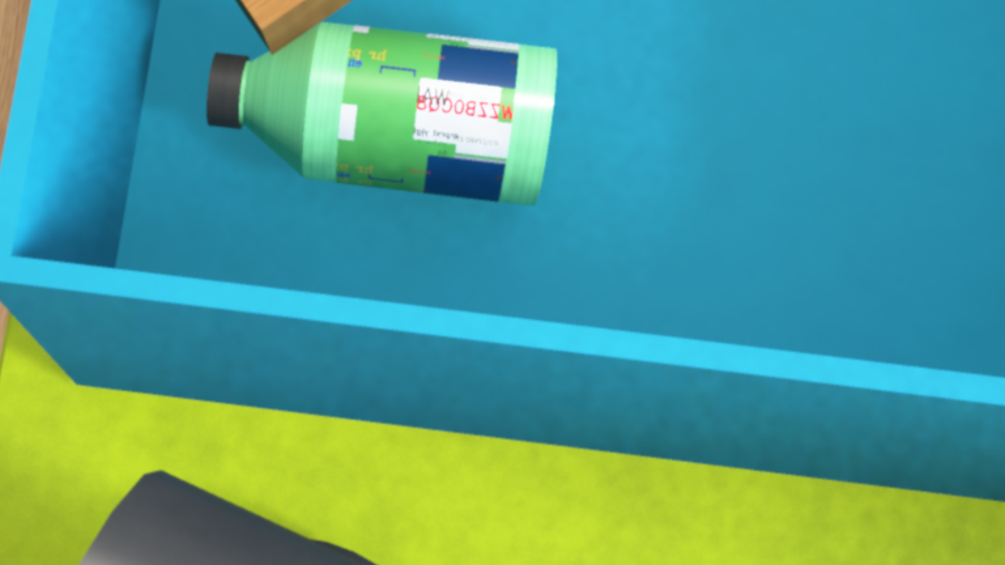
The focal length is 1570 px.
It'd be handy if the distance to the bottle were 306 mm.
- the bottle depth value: 610 mm
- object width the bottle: 62 mm
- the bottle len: 137 mm
